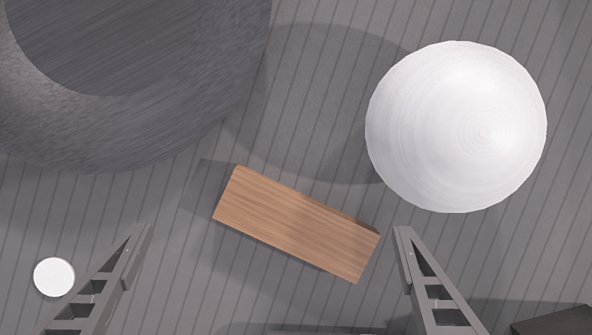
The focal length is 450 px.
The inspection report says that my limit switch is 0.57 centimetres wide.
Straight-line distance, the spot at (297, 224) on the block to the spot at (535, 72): 13 centimetres.
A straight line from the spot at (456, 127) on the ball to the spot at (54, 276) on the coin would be 19 centimetres long.
